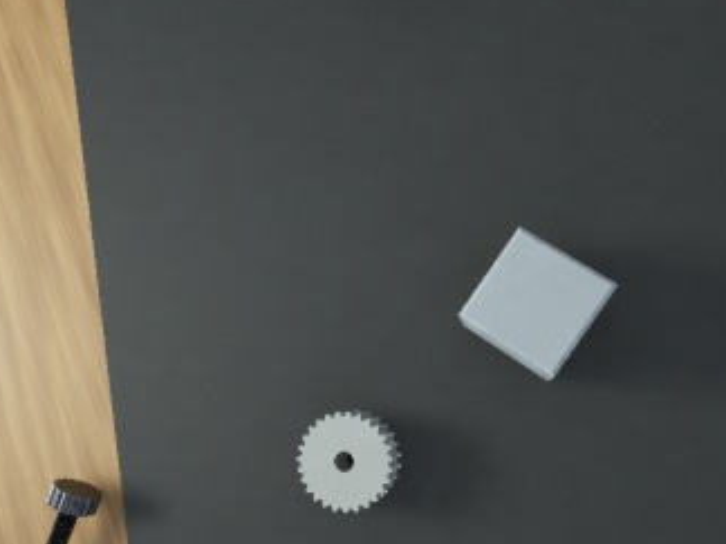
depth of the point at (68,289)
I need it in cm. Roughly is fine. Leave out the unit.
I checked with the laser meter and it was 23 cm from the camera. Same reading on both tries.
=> 23
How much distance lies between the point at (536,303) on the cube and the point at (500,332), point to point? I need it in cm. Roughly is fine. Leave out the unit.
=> 1
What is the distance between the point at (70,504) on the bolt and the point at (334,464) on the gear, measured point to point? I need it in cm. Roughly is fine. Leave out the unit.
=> 9
